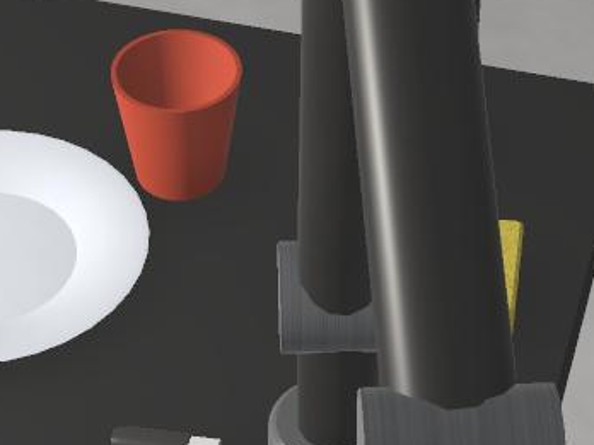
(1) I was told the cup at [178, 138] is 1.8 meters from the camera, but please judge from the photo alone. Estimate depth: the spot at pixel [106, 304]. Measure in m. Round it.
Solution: Close to 1.27 meters.
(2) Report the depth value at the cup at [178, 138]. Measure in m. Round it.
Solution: I'd estimate 1.31 meters.
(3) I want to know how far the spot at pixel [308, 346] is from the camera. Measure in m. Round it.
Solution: It's about 1.1 meters away.
